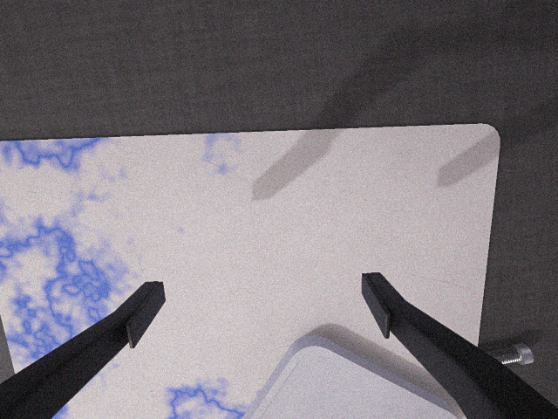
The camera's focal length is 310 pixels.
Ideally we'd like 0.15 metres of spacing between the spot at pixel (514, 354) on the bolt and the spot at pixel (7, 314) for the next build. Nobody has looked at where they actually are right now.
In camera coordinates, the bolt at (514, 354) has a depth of 0.2 metres.
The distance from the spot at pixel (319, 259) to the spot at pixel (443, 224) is 0.08 metres.
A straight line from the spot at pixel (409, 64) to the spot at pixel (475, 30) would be 0.04 metres long.
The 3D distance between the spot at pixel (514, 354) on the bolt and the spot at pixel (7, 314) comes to 0.33 metres.
